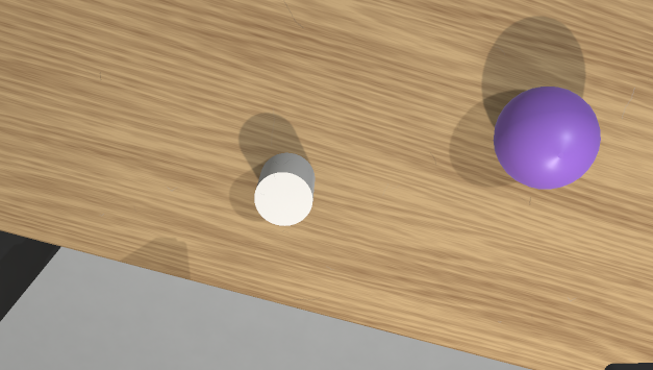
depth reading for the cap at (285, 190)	0.299 m
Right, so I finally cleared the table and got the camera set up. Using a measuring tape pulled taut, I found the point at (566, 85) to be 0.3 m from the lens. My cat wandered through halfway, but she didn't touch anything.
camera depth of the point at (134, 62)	0.301 m
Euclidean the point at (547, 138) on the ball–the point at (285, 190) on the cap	0.109 m
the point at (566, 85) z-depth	0.3 m
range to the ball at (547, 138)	0.266 m
